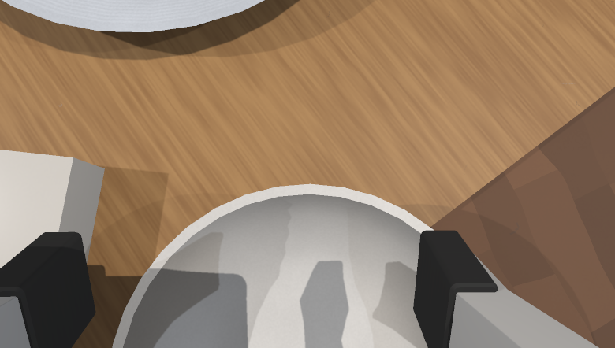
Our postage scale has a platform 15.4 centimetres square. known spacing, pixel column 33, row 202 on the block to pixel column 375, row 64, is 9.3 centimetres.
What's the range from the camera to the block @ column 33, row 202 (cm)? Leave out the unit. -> 10.3
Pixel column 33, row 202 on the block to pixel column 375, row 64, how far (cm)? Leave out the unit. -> 9.3
